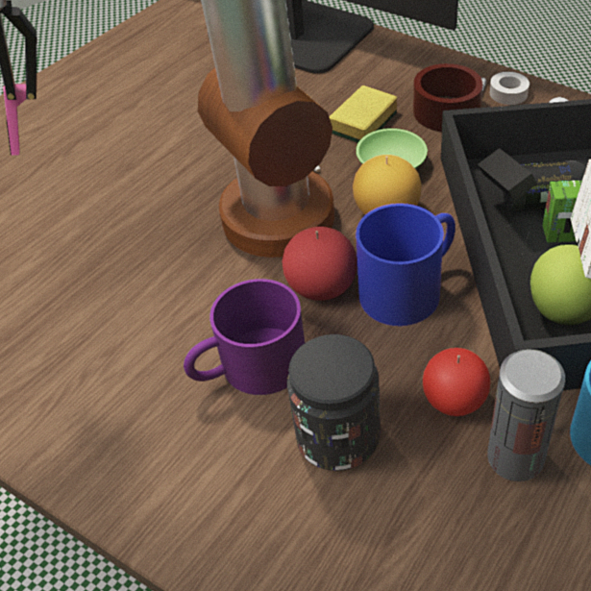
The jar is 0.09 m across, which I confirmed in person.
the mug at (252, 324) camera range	1.013 m.
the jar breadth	0.09 m.
